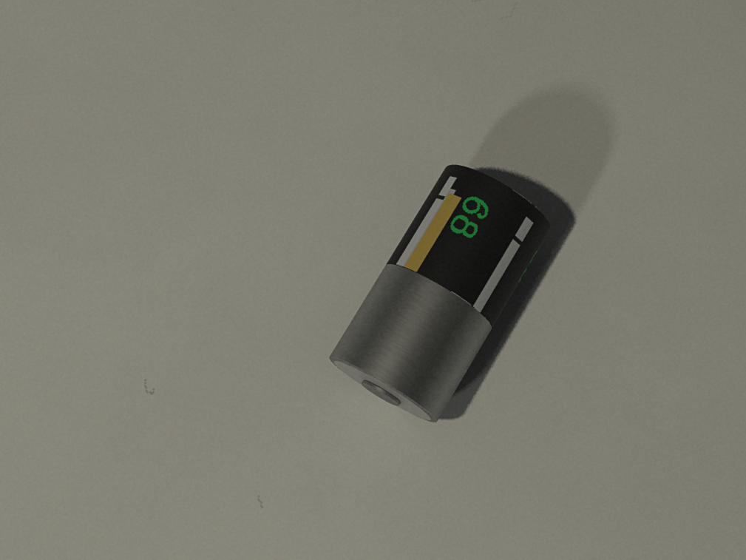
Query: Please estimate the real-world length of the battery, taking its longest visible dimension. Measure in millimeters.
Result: 64
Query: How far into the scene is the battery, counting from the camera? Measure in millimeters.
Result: 402
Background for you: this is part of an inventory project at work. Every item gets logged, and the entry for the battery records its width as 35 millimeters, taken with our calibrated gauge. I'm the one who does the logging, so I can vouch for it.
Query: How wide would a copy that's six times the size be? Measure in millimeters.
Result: 210
